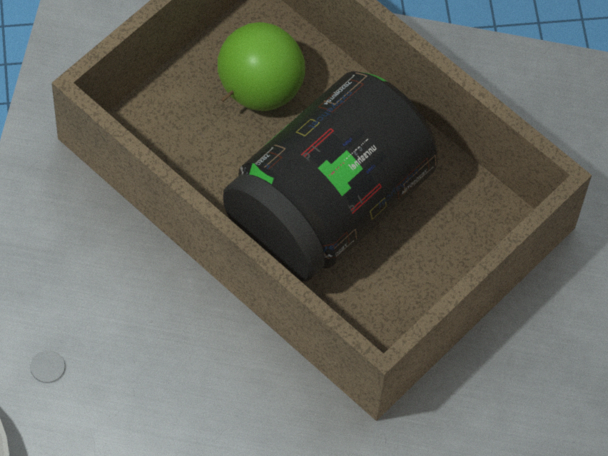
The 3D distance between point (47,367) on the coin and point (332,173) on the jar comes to 0.2 m.
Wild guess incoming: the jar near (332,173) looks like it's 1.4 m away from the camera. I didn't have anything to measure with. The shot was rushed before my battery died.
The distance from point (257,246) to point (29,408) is 0.2 m.
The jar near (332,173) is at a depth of 1.5 m.
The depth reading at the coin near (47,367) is 1.5 m.
